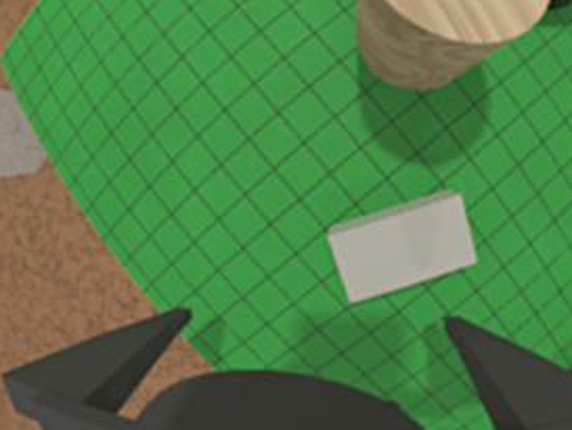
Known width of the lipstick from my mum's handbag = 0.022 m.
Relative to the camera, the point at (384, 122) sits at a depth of 0.154 m.
